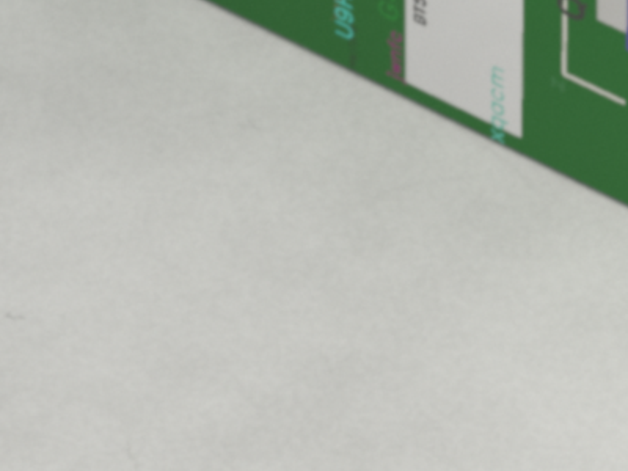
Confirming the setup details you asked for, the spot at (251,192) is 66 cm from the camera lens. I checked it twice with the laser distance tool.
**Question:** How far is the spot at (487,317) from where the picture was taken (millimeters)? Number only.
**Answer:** 641

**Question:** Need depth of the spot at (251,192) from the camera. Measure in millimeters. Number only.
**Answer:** 660

